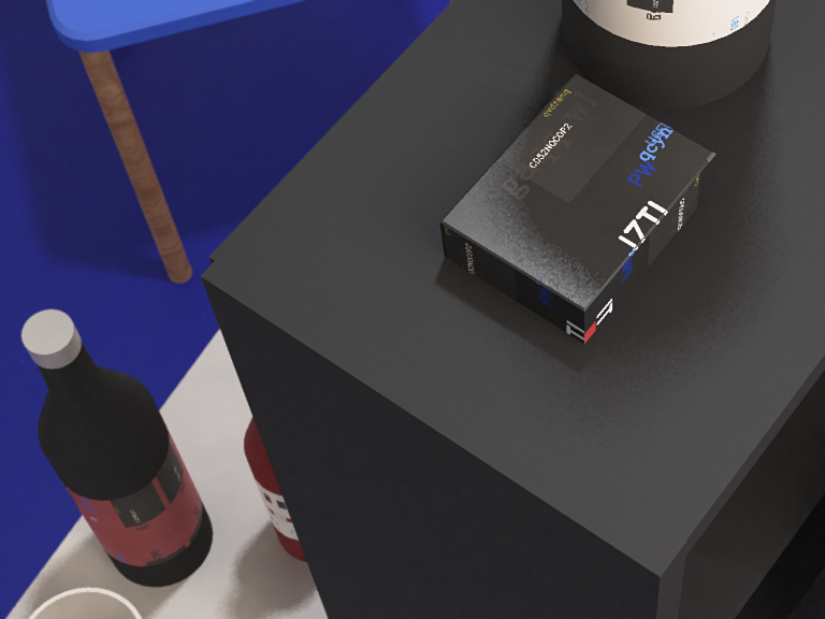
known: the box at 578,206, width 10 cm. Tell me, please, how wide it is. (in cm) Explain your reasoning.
Real size ≈ 10.0 cm (your figure)
Answer: 10.0 cm
